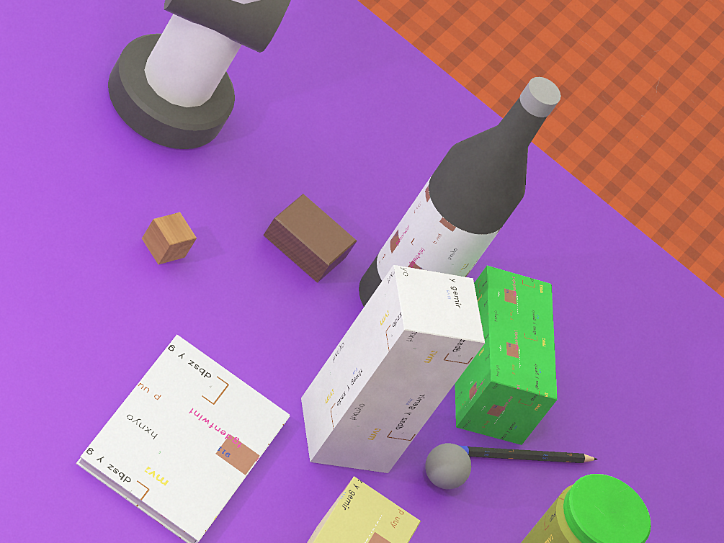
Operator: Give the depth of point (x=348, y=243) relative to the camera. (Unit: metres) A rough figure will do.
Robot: ~3 m
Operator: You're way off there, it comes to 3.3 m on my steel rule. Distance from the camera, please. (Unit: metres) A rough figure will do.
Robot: 3.3 m
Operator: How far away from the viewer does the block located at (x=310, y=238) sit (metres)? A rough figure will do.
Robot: ~3.3 m
